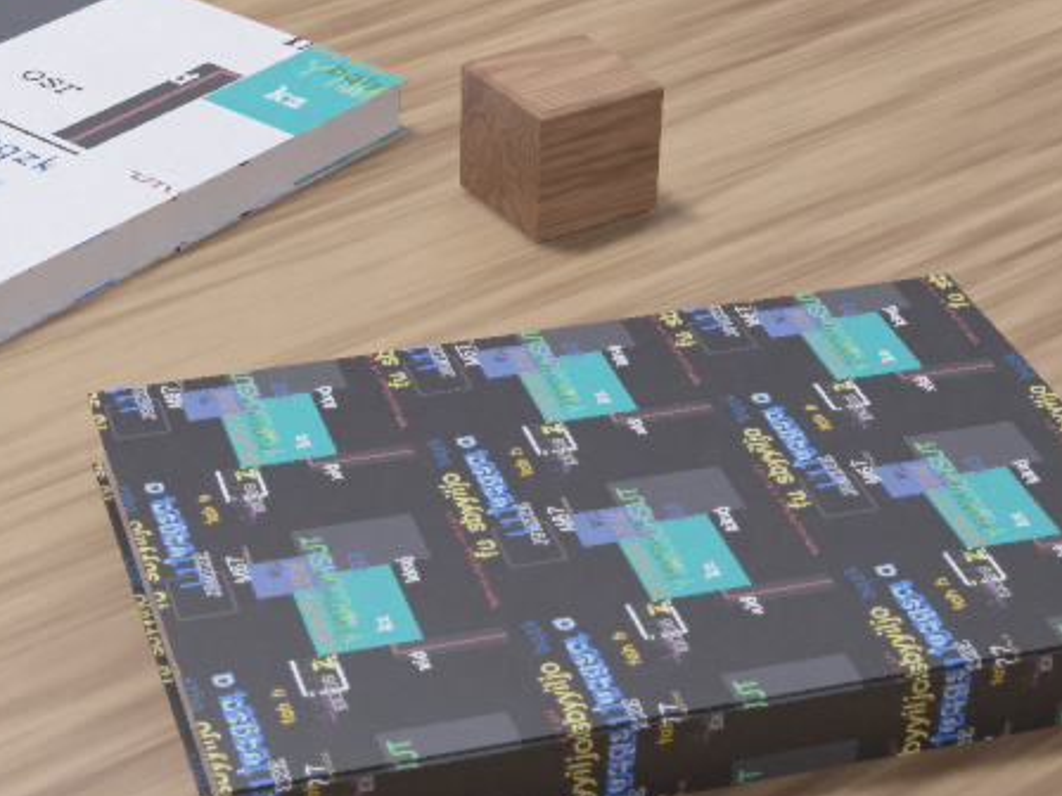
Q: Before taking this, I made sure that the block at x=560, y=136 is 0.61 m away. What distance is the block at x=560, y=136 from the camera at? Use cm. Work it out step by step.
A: Distance = 61.0 cm (as stated)
So the depth is 61.0 cm.
